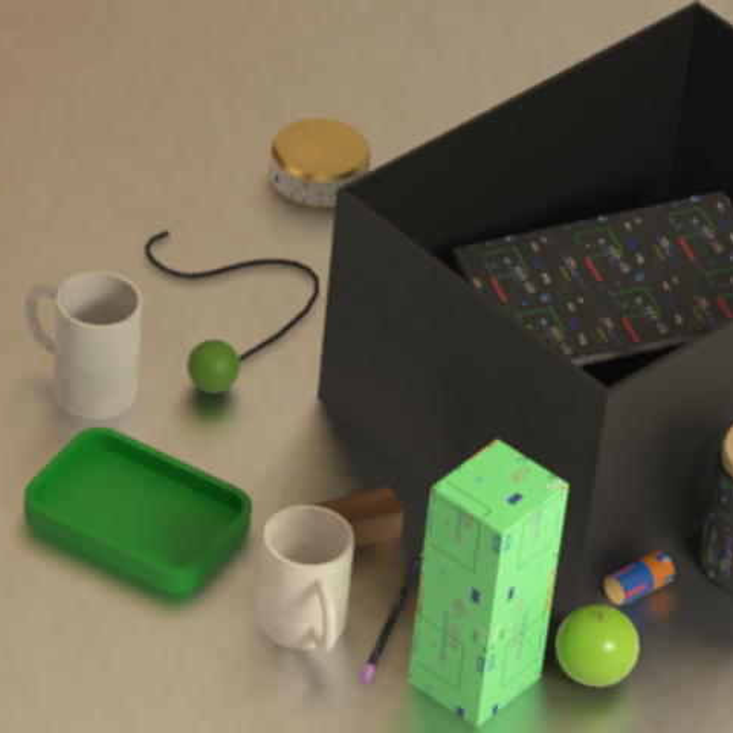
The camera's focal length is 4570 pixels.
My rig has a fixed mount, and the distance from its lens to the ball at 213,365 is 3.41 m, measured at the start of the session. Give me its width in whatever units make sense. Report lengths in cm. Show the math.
Distance: about 341.0 cm (from the question)
Edges: (195, 348), (231, 383)
Span in pixels = sqrt((231 - 195)^2 + (383 - 348)^2) = 50 px
Actual span = distance * span in pixels / focal length = 341.0 * 50 / 4570 = 3.7 cm
